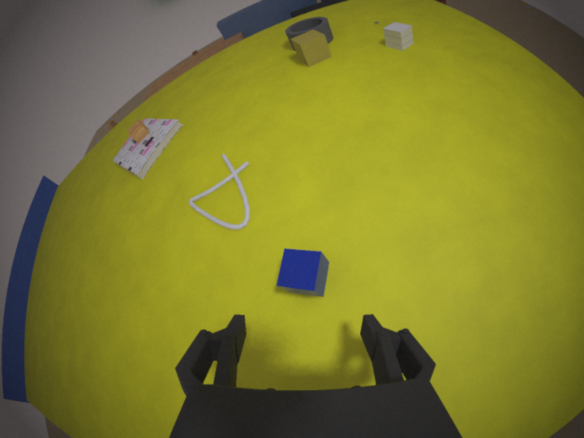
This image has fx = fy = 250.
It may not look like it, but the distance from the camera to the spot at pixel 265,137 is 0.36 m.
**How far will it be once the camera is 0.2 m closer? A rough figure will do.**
0.16 m

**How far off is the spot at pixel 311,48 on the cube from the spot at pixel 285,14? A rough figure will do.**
1.58 m

